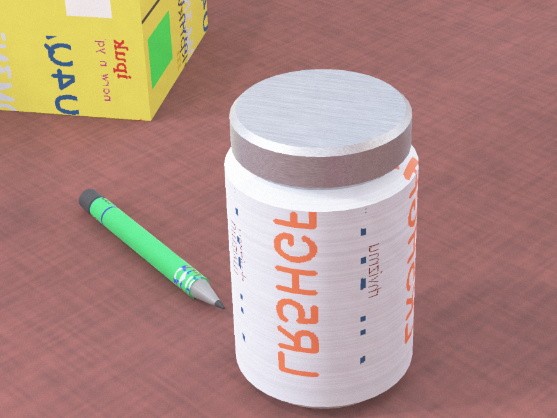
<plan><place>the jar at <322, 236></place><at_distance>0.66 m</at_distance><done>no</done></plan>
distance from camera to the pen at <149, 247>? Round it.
Approx. 0.51 m

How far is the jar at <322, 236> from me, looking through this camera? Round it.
Approx. 0.39 m

